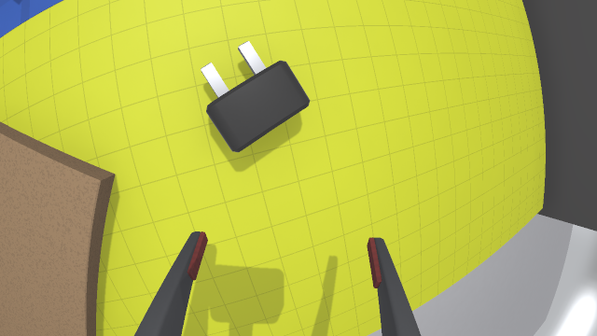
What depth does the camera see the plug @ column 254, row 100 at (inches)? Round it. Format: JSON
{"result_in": 5}
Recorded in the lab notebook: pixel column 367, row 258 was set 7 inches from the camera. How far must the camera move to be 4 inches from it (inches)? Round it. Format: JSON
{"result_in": 3}
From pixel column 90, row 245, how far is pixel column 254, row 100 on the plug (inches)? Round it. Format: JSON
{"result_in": 4}
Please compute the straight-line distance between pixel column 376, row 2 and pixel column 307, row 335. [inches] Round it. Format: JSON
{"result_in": 10}
